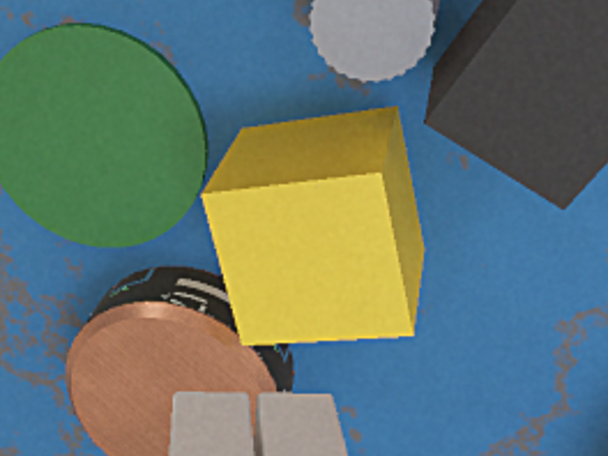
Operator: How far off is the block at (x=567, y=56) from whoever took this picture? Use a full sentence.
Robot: Relative to the camera, the block at (x=567, y=56) sits at a depth of 25.9 centimetres.
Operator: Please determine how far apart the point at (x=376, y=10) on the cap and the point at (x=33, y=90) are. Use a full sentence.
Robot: The 3D distance between the point at (x=376, y=10) on the cap and the point at (x=33, y=90) comes to 13.6 centimetres.
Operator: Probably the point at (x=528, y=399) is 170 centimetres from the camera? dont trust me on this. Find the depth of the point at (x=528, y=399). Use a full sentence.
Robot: The depth of the point at (x=528, y=399) is 37.1 centimetres.
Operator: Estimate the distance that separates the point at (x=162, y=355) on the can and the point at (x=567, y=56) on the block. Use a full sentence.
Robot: Taking depth into account, the point at (x=162, y=355) on the can and the point at (x=567, y=56) on the block are 17.5 centimetres apart.
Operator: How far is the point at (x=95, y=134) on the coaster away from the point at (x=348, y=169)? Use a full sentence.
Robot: The point at (x=95, y=134) on the coaster and the point at (x=348, y=169) are 10.9 centimetres apart.
